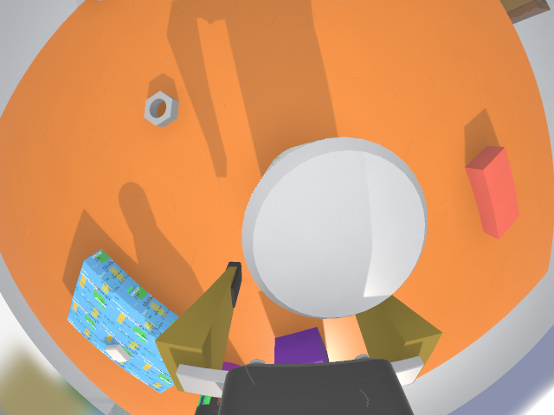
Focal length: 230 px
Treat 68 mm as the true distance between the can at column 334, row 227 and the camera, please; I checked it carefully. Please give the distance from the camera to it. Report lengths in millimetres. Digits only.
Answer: 68
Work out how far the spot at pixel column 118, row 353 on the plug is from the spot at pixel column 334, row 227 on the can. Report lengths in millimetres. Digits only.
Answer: 294
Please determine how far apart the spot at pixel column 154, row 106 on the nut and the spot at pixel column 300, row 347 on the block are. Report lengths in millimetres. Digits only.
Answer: 259
